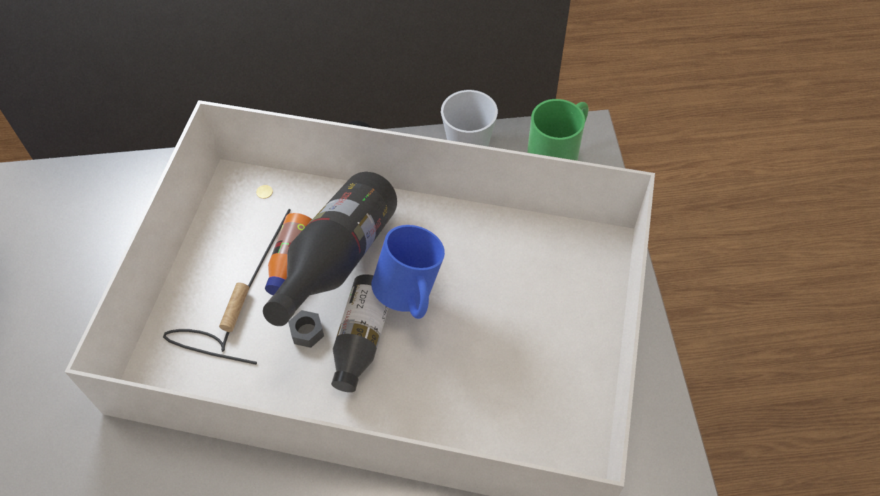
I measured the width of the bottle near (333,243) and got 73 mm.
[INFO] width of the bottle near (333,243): 73 mm
